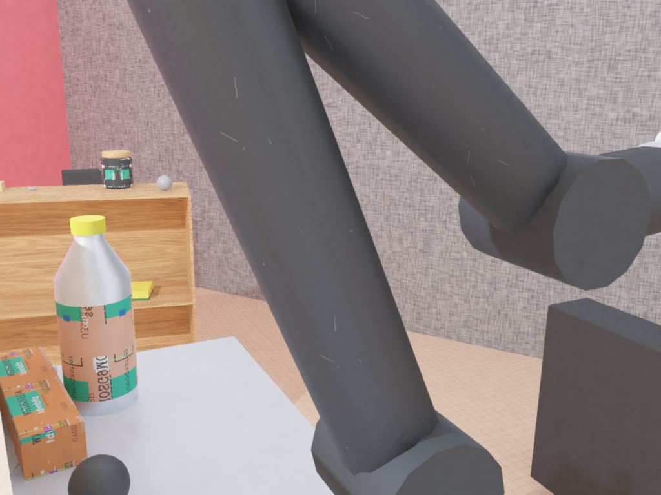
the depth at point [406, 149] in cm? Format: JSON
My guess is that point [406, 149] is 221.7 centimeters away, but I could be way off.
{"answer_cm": 303.9}

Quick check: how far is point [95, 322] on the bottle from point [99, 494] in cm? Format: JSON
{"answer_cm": 17.7}

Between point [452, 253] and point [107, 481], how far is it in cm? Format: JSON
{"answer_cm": 270.1}

